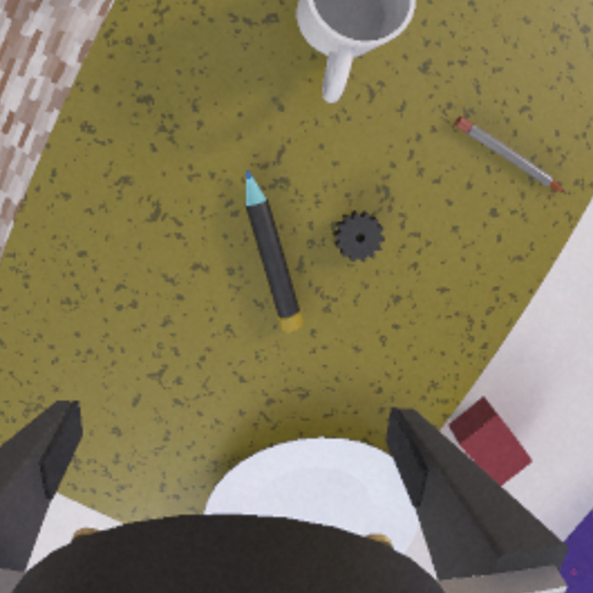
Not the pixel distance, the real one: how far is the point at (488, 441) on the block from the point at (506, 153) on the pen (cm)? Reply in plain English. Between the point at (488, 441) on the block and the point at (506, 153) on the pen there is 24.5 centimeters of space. You said it's 24.5 centimeters.
